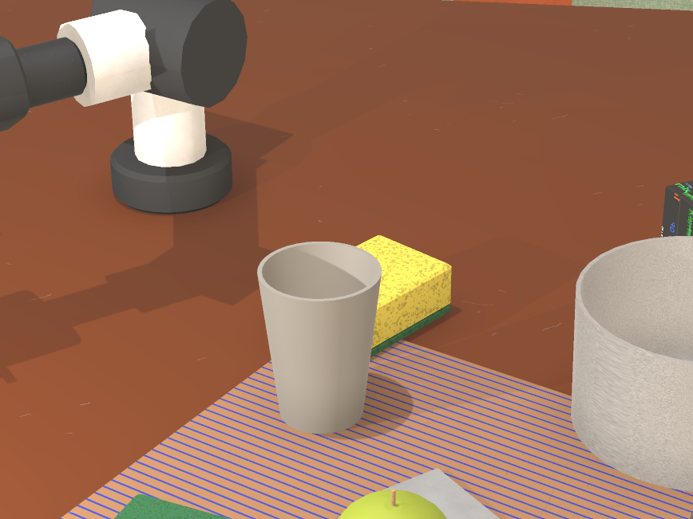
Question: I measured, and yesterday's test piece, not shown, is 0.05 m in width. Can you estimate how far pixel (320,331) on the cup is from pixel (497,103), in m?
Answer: 0.592

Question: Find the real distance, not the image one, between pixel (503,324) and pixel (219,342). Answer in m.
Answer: 0.208

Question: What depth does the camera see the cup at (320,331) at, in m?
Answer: 1.096

